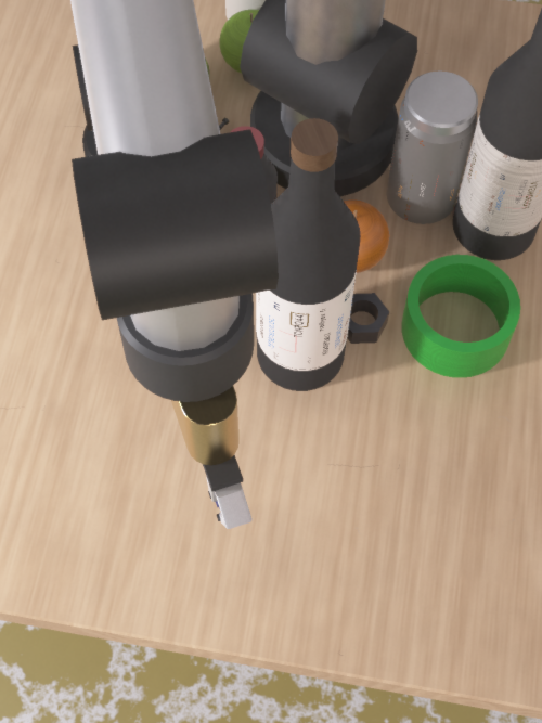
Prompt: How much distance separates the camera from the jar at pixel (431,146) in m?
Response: 0.965 m

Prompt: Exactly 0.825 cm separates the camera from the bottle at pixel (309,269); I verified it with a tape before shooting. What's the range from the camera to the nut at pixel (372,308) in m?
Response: 1.021 m

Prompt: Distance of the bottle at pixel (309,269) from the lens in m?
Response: About 0.825 m, going by the photo. Is 0.825 cm a typo?

